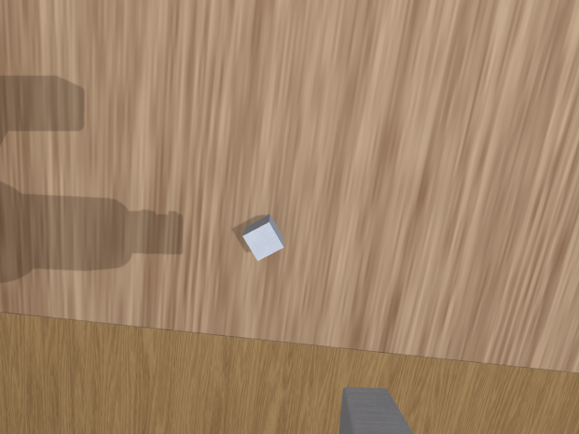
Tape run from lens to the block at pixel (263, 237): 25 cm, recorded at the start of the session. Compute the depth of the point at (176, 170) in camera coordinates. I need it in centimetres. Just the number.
25.7
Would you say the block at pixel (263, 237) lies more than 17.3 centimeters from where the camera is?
Yes.
